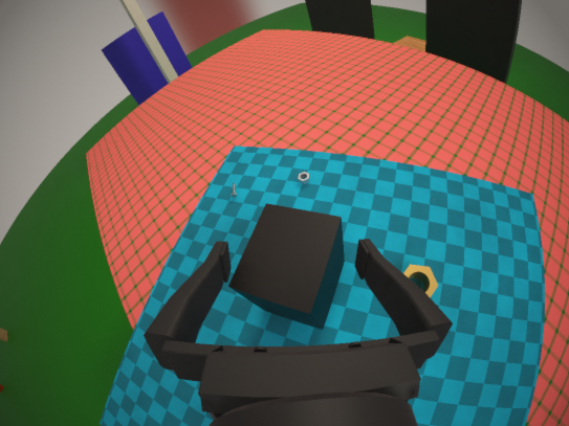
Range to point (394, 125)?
I'd say 32.1 cm.
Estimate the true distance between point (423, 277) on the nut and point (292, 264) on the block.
roughly 12.6 cm
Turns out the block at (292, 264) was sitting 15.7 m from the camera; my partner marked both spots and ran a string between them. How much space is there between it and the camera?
About 15.7 cm, going by the photo. Is 15.7 m a typo?
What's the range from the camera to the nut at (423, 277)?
Roughly 19.3 cm.
